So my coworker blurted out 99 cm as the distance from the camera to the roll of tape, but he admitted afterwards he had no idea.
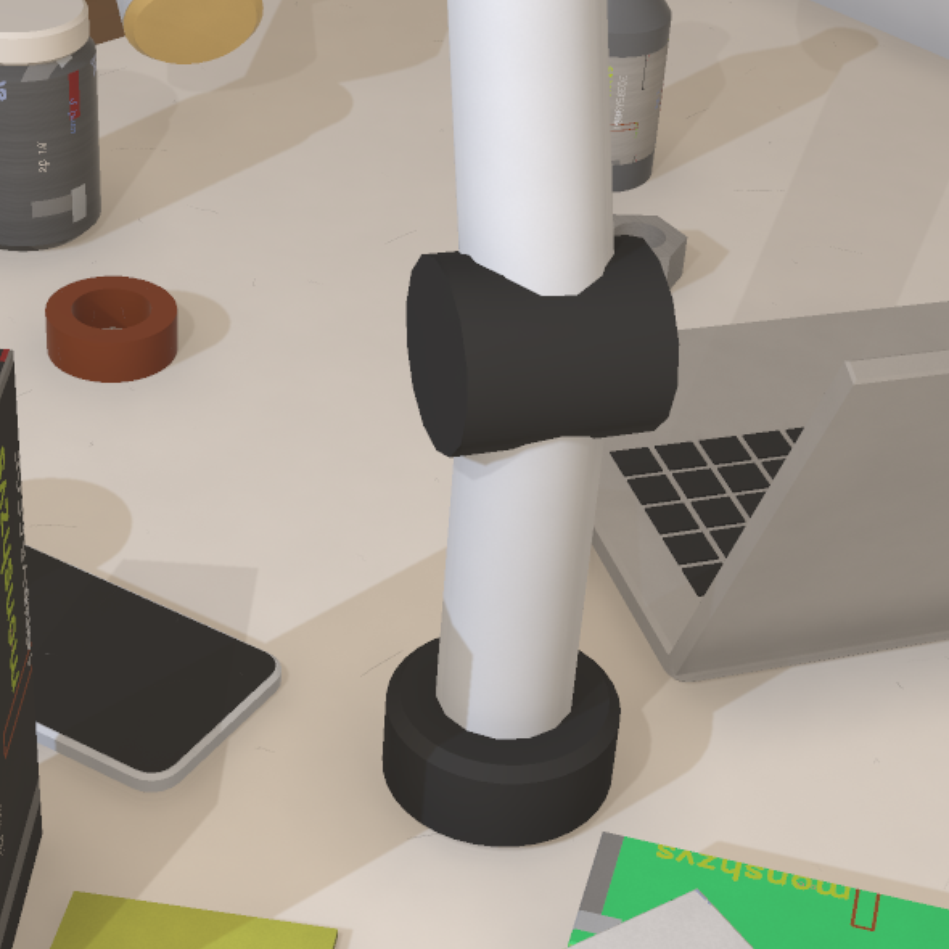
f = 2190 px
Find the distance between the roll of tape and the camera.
88 cm.
